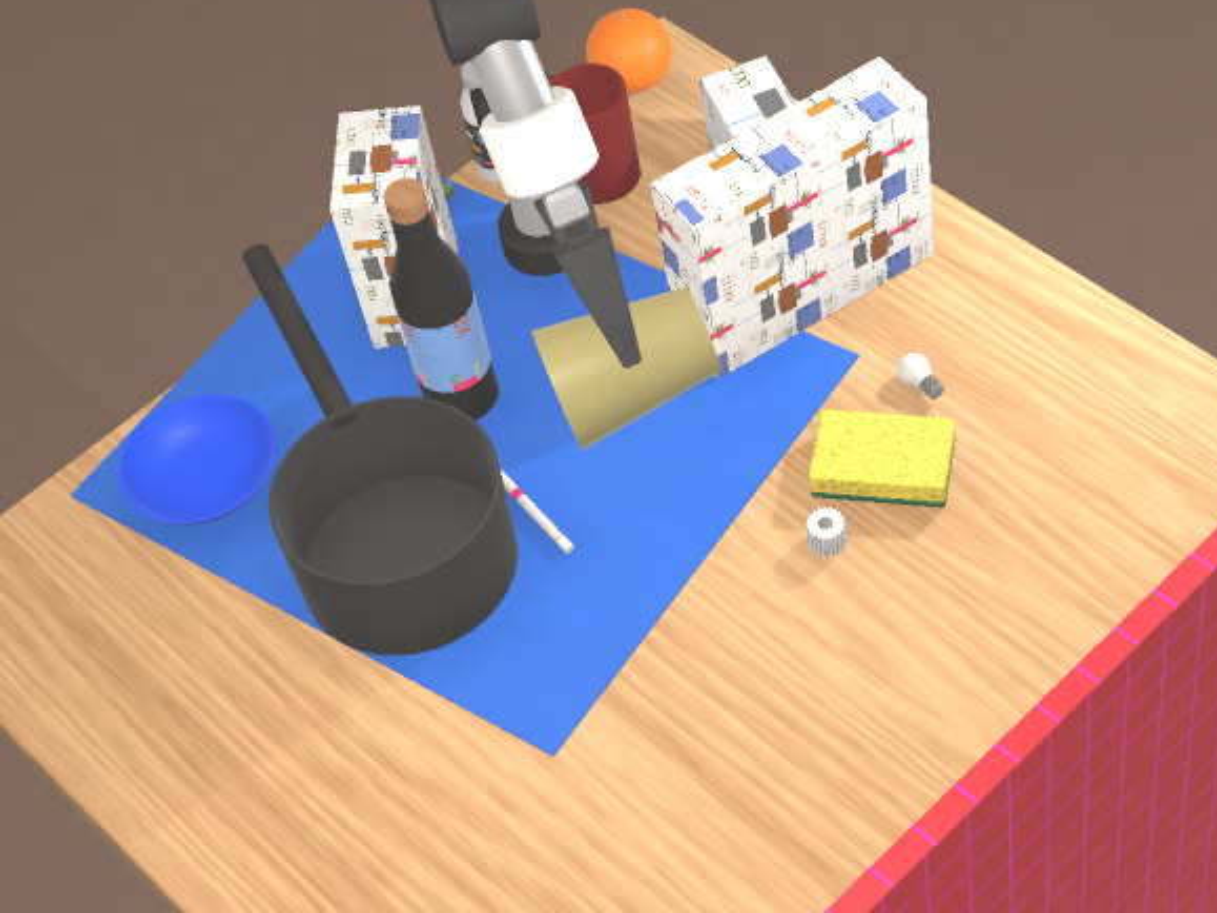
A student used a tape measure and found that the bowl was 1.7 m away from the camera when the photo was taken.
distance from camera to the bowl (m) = 1.7
